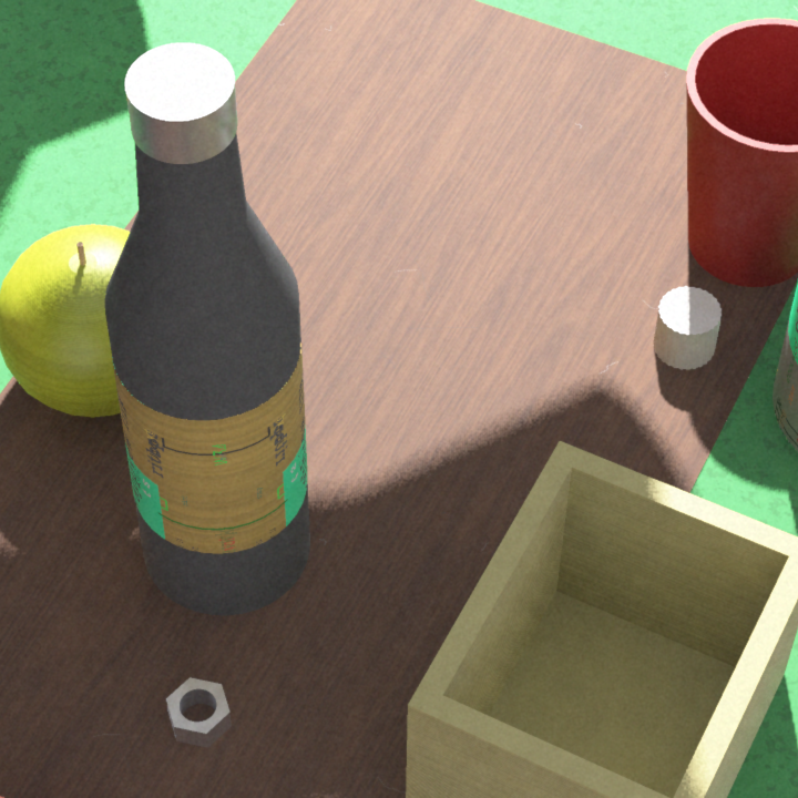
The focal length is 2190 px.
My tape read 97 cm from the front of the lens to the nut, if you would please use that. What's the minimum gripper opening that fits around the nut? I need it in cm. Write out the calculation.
Distance ≈ 97.0 cm (as stated)
Edges: (170, 720), (227, 704)
Size in the image = √((227 - 170)² + (720 - 704)²) = 59 px
True size = distance · size in the image / focal length = 97.0 · 59 / 2190 = 2.6 cm
